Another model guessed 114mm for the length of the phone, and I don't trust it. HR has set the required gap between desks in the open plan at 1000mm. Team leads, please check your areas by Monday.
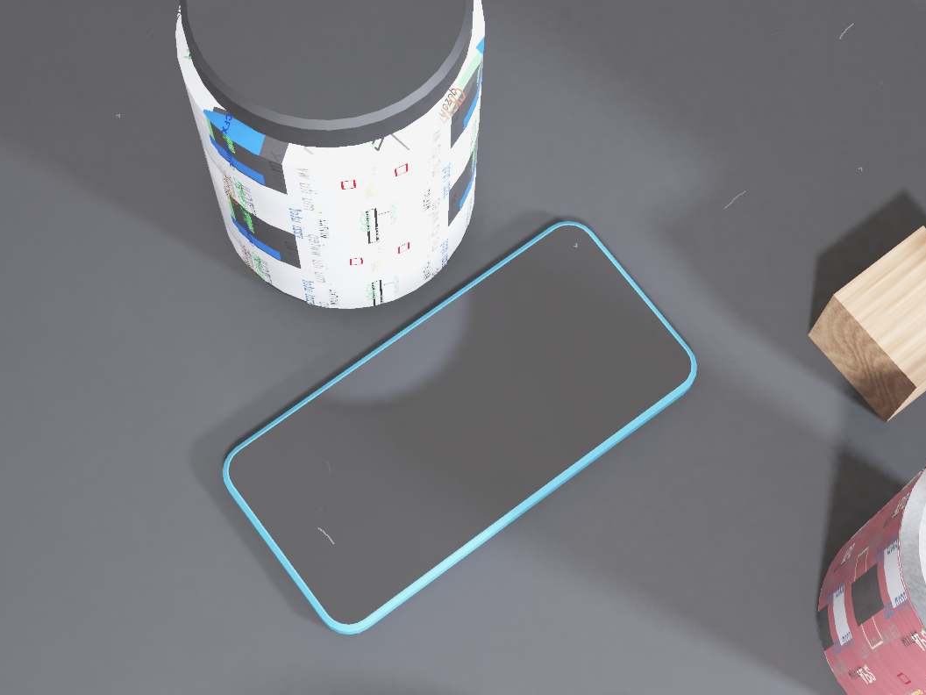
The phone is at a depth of 572mm.
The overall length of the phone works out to 151mm.
